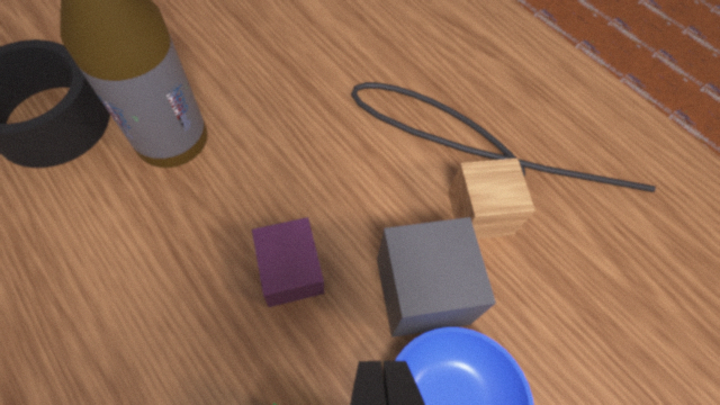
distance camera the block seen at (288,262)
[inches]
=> 12.6 inches
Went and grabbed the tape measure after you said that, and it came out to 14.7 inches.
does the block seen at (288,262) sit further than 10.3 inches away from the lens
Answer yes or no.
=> yes
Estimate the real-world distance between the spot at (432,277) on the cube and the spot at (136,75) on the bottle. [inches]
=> 10.4 inches
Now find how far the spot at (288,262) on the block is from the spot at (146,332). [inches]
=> 5.1 inches
